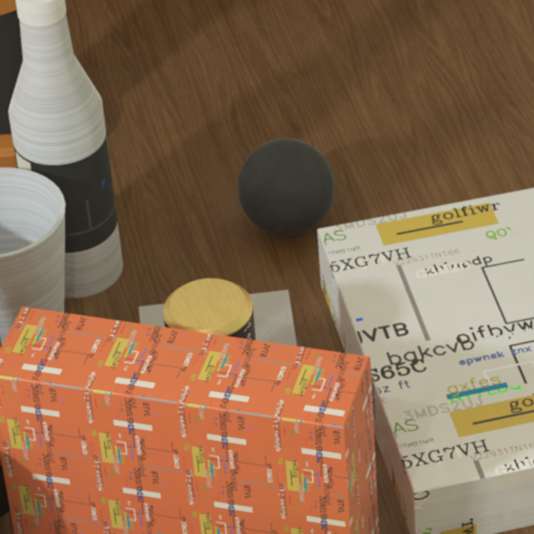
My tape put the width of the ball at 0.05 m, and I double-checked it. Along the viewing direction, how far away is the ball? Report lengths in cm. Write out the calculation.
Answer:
True size = 5.0 cm (given)
Opposite edges: (237, 187), (334, 187)
Size in pixels = 334 - 237 = 97 px
Focal length ≈ 2670 px
Distance = focal length × true size / size in pixels = 2670 × 5.0 / 97 = 137.6 cm
